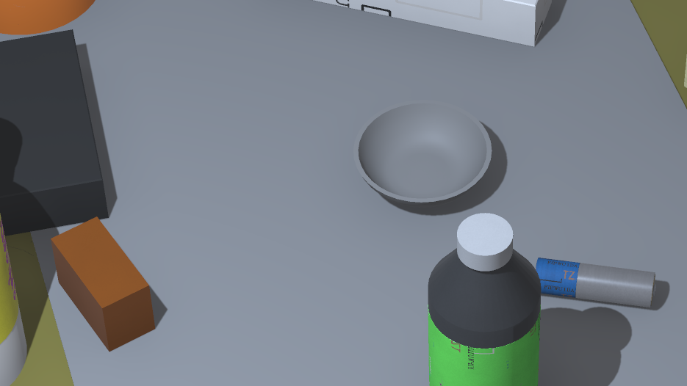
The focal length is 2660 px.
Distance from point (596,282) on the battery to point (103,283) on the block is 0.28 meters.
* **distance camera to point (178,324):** 1.53 meters.
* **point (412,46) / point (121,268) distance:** 0.27 meters.
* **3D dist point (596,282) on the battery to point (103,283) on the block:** 0.28 meters.
